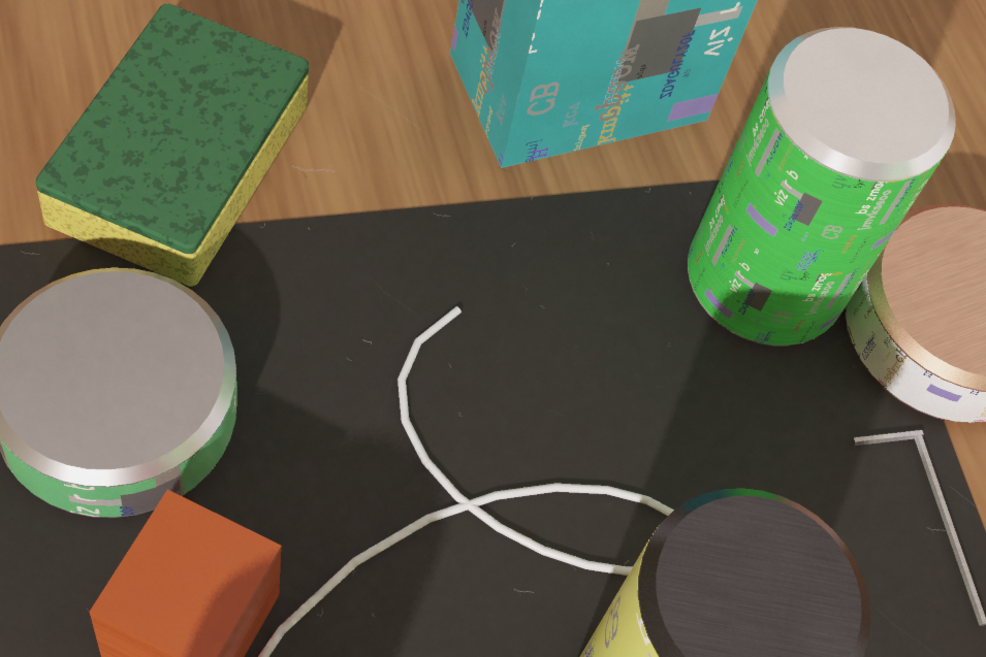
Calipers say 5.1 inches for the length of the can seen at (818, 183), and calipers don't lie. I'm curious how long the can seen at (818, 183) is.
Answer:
5.1 inches.
